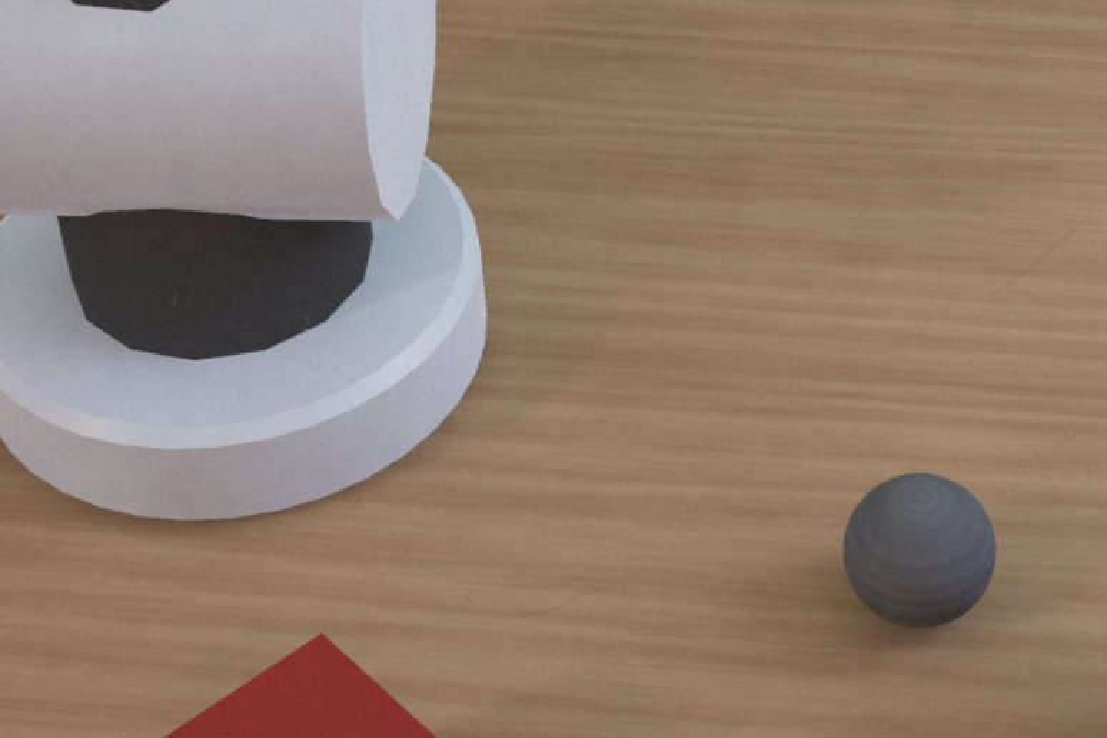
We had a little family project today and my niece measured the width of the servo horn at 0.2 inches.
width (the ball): 1.5 inches
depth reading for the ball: 28 inches
